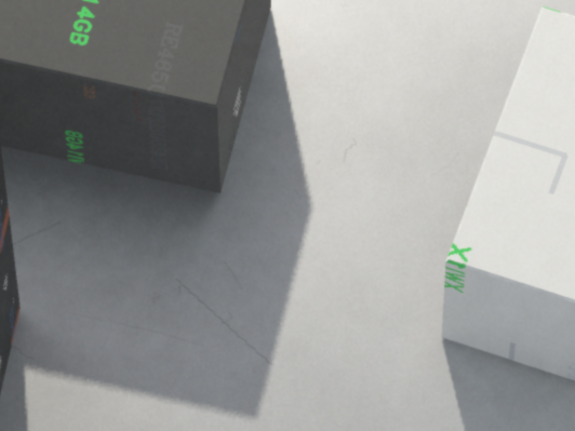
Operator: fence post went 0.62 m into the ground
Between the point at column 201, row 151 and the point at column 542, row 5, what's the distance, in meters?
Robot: roughly 0.13 m
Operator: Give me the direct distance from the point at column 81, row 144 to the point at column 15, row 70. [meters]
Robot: roughly 0.05 m
